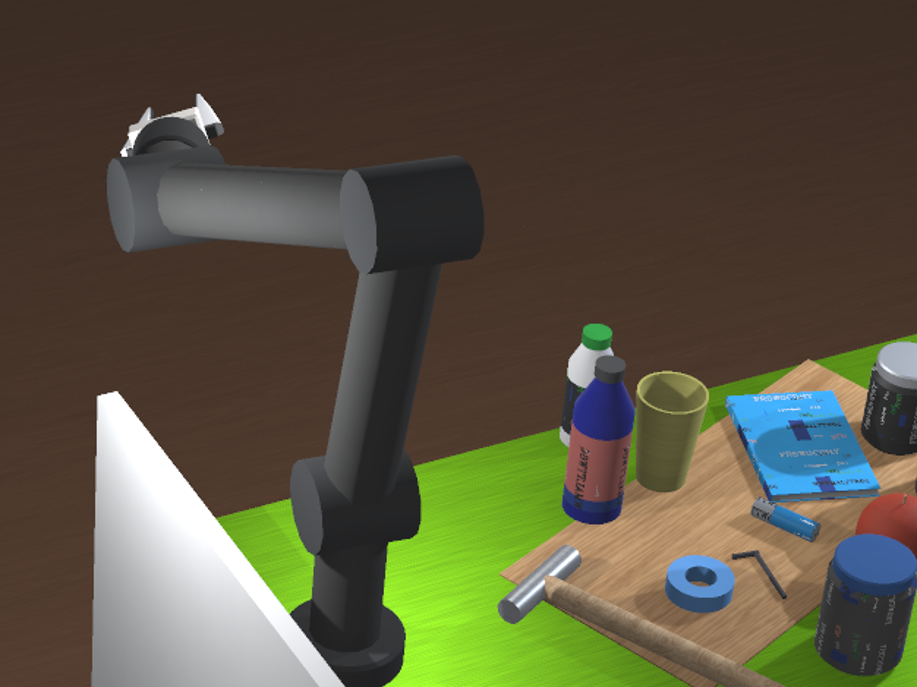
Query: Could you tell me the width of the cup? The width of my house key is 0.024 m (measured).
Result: Roughly 0.06 m.
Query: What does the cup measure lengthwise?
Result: 0.12 m.
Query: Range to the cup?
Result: It's 3.35 m away.
